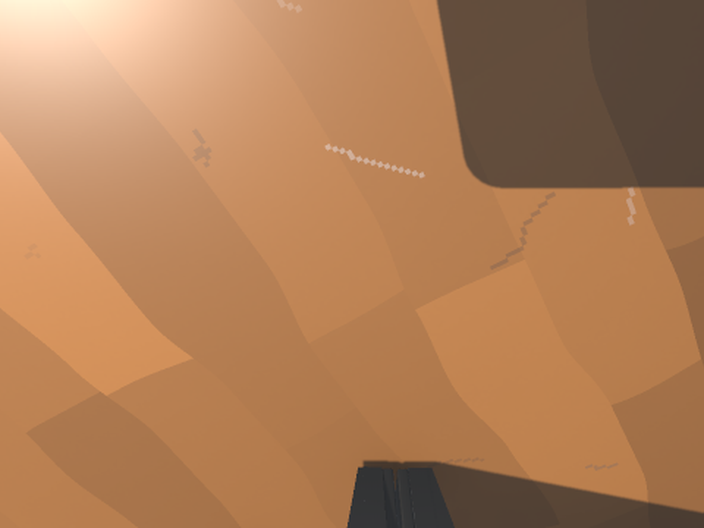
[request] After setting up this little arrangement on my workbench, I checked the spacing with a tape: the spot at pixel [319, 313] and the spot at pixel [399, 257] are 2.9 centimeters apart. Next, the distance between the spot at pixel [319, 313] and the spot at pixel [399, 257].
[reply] 2.9 centimeters
